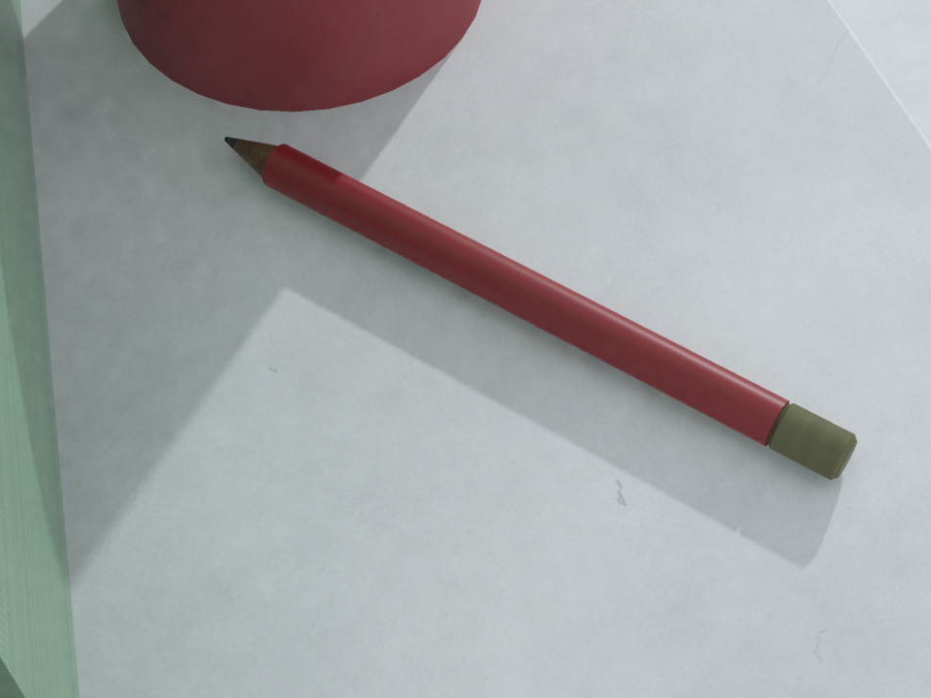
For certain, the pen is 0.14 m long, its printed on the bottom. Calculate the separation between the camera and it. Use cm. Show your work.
Physical size = 14.0 cm (your figure)
Edge pixels: (224, 139), (848, 460)
Size in pixels = sqrt((848 - 224)^2 + (460 - 139)^2) = 702 px
Focal length ≈ 1620 px
Depth = focal length * physical size / size in pixels = 1620 * 14.0 / 702 = 32.3 cm
